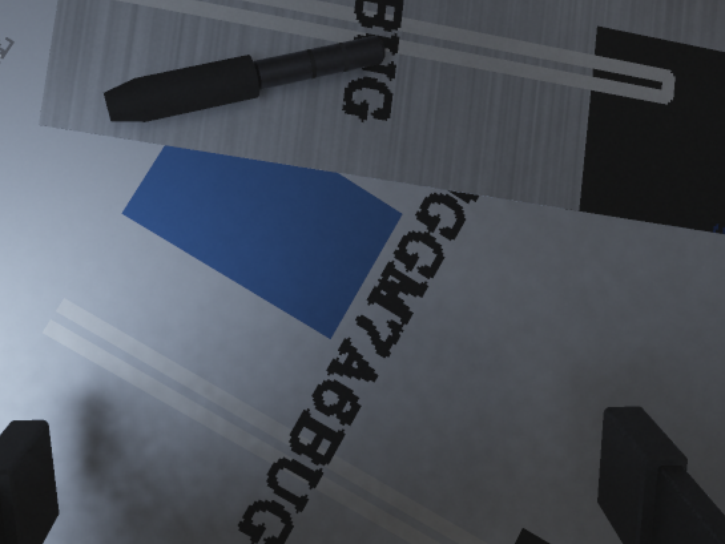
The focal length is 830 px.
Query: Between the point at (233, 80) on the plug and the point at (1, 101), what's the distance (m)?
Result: 0.049 metres
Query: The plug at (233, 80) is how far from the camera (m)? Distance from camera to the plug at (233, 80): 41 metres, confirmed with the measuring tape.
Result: It looks closer to 0.173 metres, so I'd double-check that 41 metres.
